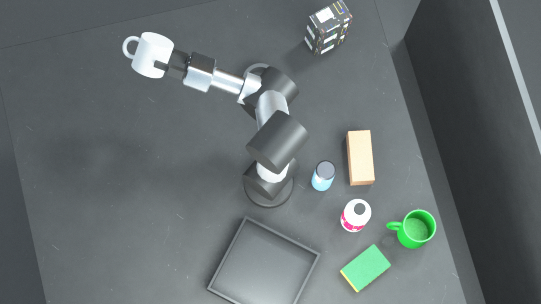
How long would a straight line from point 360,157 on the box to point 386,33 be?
1.07 m
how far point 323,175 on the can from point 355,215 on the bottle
0.13 m
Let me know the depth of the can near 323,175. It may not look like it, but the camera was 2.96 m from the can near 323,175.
2.96 m
